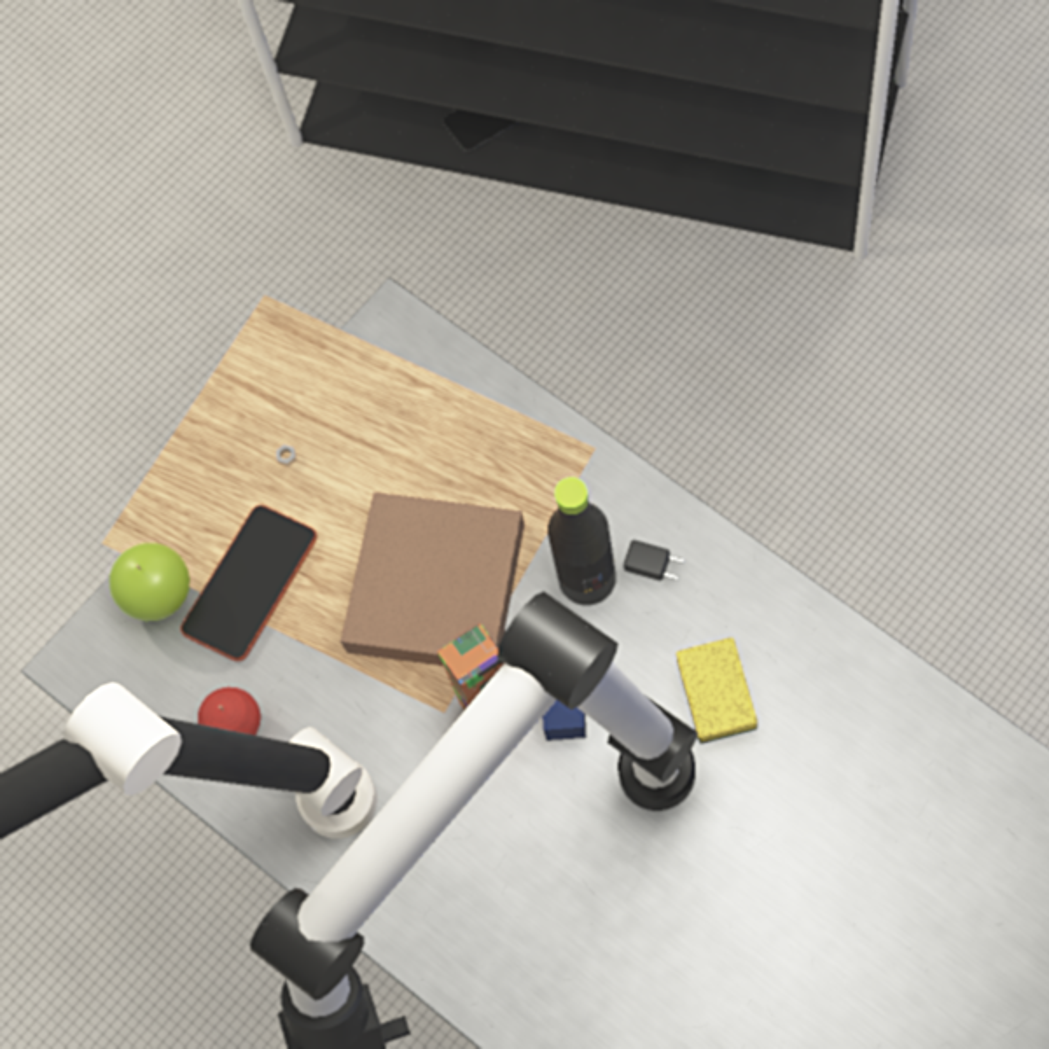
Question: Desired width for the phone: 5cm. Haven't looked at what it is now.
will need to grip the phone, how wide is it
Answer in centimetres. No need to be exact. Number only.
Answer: 7

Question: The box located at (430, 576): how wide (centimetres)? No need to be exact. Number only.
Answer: 16

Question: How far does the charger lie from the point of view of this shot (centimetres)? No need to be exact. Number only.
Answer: 208

